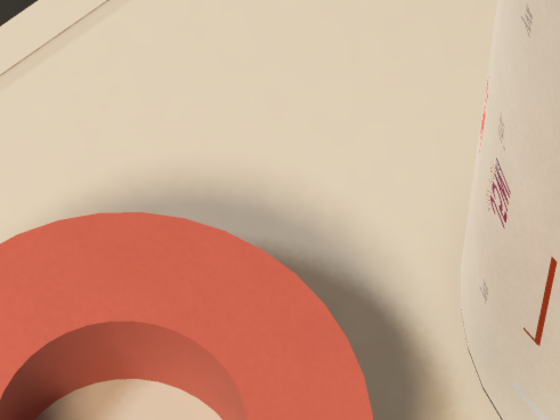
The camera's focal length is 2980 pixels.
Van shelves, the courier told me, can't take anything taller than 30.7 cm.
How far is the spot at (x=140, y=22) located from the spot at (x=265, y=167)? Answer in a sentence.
Measured point to point, the spot at (x=140, y=22) and the spot at (x=265, y=167) are 2.8 cm apart.
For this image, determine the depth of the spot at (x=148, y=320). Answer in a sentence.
The z-distance from the camera to the spot at (x=148, y=320) is 37.2 cm.
